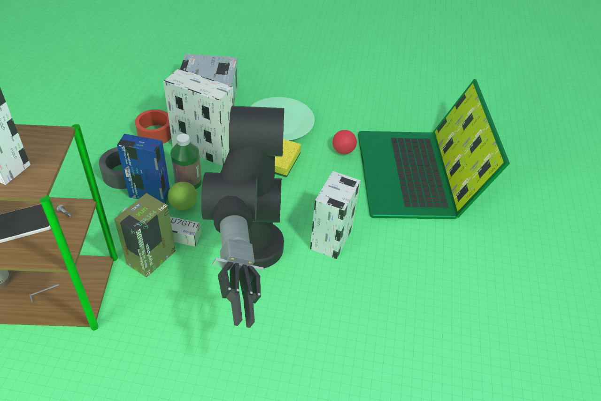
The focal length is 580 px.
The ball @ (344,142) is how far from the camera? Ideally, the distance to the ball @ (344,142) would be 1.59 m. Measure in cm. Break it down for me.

Physical span ≈ 6.4 cm
Opposite edges: (332, 142), (356, 142)
Apparent span = 356 - 332 = 24 px
Depth = focal length × physical span / apparent span = 580 × 6.4 / 24 = 154.7 cm
